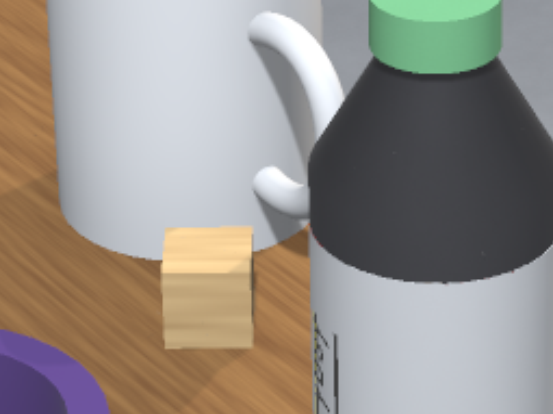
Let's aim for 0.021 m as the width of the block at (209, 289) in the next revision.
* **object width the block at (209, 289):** 0.024 m
